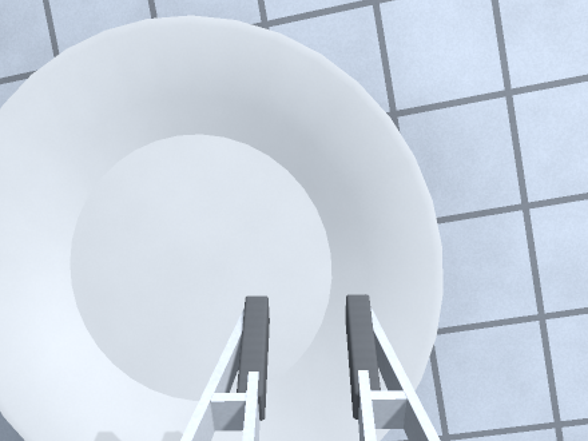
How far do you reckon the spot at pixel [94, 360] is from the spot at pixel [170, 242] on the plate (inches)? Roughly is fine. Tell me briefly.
It comes to 2 in.
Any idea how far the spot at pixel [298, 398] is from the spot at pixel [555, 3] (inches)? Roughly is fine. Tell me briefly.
It's about 6 in.
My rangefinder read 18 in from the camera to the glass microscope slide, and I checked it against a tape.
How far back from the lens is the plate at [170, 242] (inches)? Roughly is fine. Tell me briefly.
It's roughly 10 in from the lens.
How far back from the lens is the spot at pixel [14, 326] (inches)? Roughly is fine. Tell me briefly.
I'd estimate 10 in.
